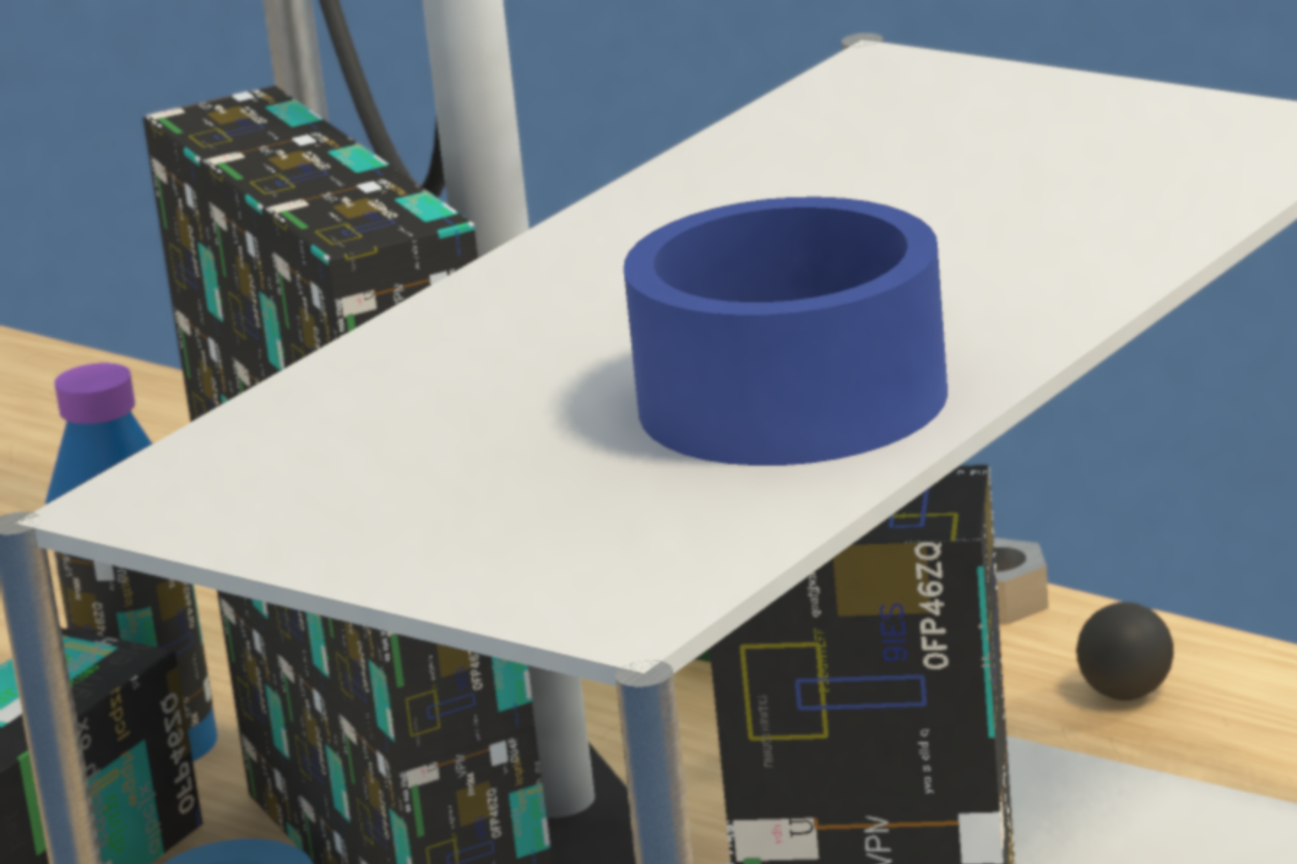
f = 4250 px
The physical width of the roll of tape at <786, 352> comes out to 0.3 ft.
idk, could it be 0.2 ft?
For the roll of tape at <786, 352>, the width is 0.3 ft.
